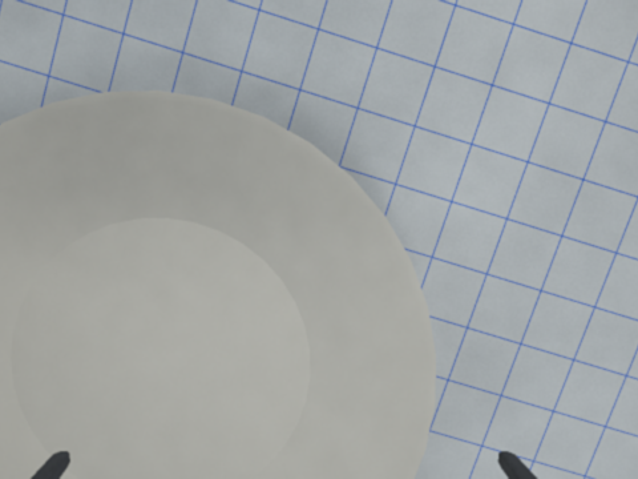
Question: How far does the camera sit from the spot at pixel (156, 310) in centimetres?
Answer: 19.6 cm.

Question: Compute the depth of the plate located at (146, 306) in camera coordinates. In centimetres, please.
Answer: 19.6 cm.

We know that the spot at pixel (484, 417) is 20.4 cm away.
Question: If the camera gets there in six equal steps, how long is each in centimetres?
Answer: 3.4 cm.

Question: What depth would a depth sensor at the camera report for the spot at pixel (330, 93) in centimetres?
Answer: 18.4 cm.

